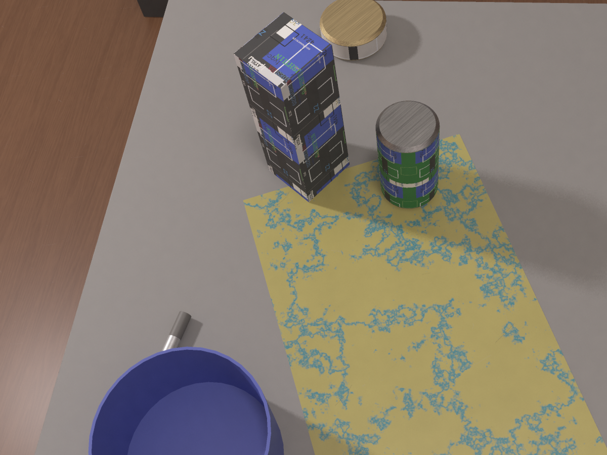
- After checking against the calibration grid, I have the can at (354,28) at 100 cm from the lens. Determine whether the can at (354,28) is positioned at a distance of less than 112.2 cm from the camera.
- Yes
